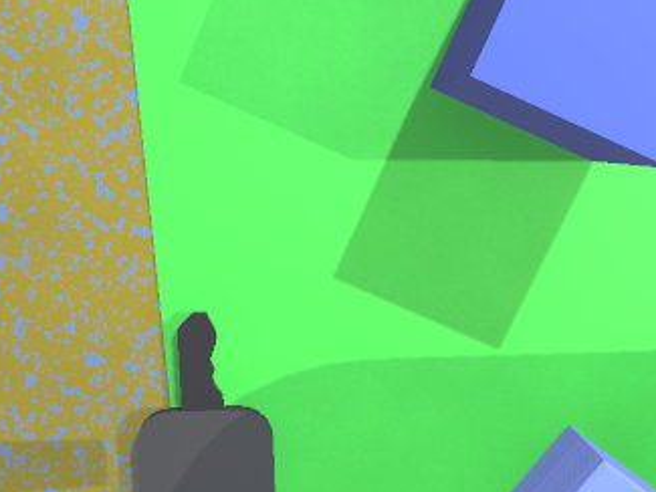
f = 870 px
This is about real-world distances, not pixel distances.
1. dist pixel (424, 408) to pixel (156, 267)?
6 centimetres
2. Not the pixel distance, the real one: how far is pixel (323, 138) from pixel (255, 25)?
2.4 centimetres
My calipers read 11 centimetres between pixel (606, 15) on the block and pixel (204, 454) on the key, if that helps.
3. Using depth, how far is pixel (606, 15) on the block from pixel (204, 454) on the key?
11 centimetres
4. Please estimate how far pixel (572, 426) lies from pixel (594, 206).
4.6 centimetres
